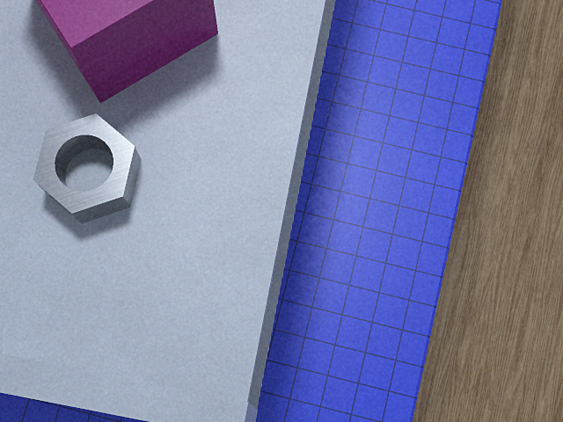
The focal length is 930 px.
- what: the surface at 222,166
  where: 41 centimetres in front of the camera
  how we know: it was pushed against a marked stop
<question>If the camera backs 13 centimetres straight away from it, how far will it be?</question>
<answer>54 centimetres.</answer>
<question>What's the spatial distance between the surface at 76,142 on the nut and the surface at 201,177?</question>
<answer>5.6 centimetres.</answer>
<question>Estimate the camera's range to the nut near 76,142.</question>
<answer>39.9 centimetres.</answer>
